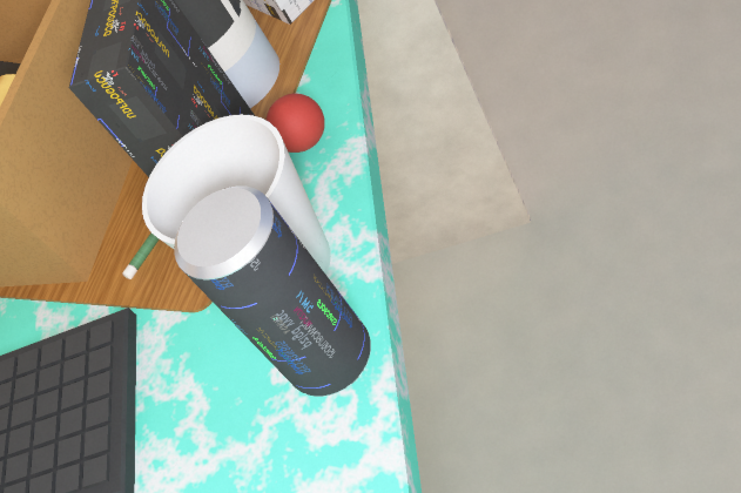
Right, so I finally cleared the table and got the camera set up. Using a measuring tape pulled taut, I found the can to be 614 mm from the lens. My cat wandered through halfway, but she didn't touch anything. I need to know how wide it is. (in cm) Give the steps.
Distance ≈ 61.4 cm, as given
Opposite edges: (238, 328), (312, 257)
Span in pixels = √((312 - 238)² + (328 - 257)²) = 103 px
Focal length ≈ 950 px
Actual span = distance × span in pixels / focal length = 61.4 × 103 / 950 = 6.7 cm
